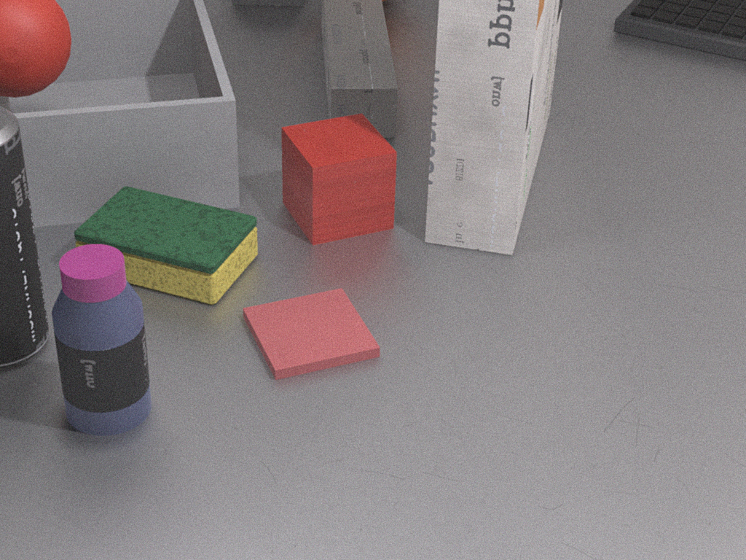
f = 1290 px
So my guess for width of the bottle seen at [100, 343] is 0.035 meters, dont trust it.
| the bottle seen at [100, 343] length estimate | 0.096 meters |
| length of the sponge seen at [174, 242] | 0.099 meters |
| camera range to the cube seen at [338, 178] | 0.764 meters |
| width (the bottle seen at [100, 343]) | 0.042 meters |
